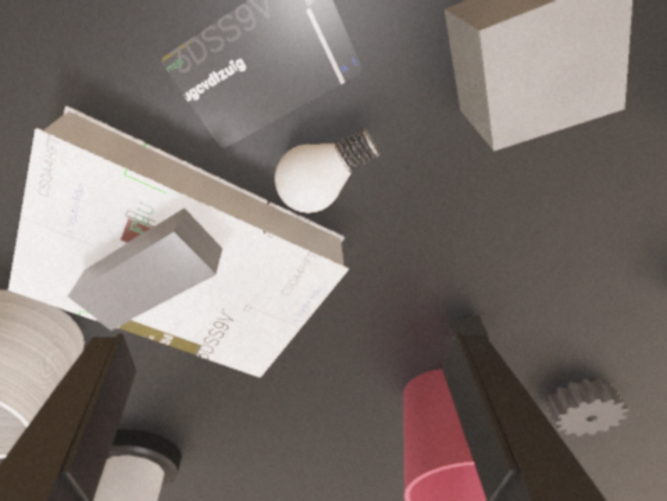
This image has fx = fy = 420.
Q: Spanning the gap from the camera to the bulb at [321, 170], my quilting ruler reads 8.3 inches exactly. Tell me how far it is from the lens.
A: 8.3 inches
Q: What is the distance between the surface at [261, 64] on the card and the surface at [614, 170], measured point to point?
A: 8 inches
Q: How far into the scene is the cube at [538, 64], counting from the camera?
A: 6.6 inches
